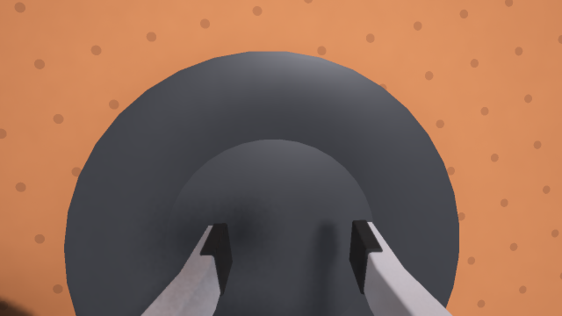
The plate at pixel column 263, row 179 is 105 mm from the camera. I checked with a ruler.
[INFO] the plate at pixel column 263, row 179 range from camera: 105 mm
